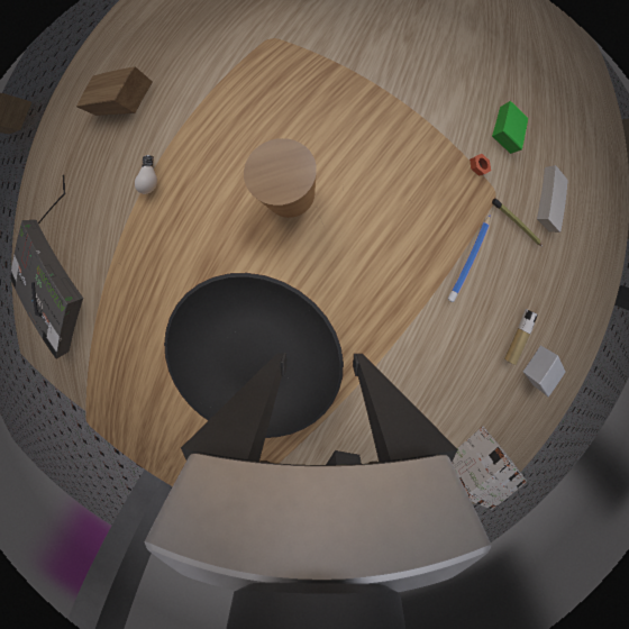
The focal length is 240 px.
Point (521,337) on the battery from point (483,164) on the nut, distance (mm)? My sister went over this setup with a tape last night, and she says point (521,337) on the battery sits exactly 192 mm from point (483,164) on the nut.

192

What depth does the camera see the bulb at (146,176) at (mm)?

154

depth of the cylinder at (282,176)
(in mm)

120

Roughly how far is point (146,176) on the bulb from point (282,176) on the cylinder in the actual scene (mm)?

141

